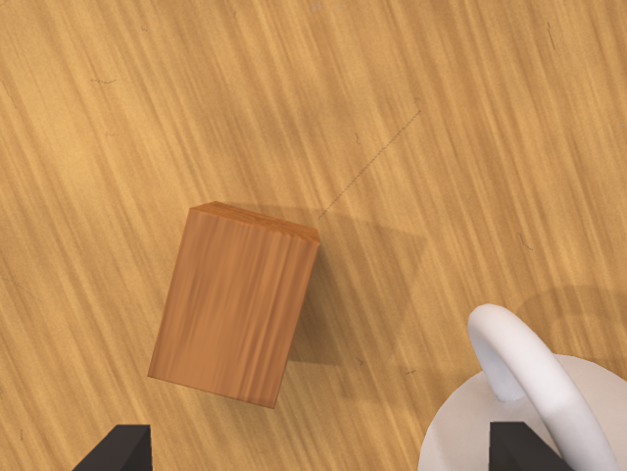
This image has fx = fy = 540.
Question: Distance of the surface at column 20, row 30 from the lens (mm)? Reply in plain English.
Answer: 176 mm.

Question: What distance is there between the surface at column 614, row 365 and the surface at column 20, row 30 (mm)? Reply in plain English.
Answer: 230 mm

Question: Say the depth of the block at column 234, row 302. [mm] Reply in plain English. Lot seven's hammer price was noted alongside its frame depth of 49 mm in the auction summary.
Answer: Approximately 144 mm.

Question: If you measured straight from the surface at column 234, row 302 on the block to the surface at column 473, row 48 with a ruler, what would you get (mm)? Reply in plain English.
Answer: About 113 mm, straight-line.

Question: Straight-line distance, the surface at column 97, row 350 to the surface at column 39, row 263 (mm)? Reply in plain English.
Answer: That's roughly 36 mm.

